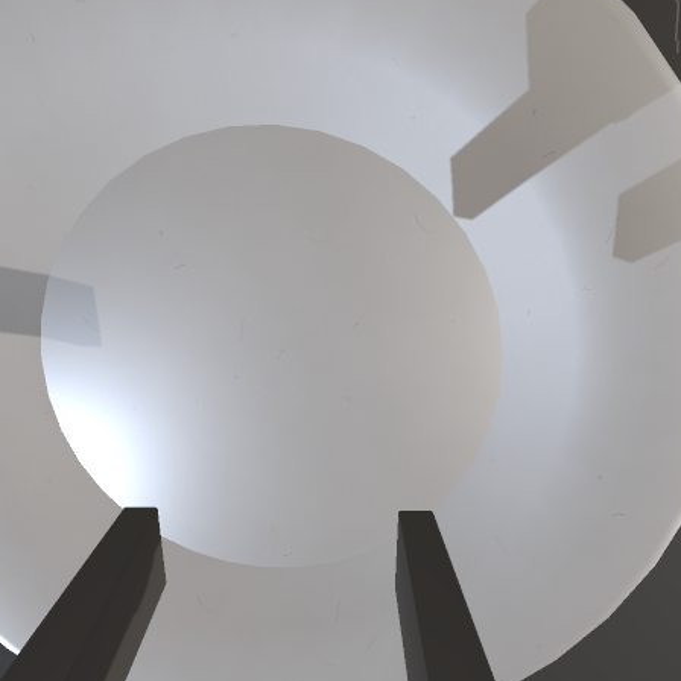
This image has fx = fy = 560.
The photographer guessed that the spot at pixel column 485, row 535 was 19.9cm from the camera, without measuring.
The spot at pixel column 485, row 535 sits 17.2cm from the camera.
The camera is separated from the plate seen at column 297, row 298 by 15.8cm.
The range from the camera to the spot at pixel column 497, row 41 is 12.8cm.
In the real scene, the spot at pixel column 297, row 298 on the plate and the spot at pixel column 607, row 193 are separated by 8.2cm, point to point.
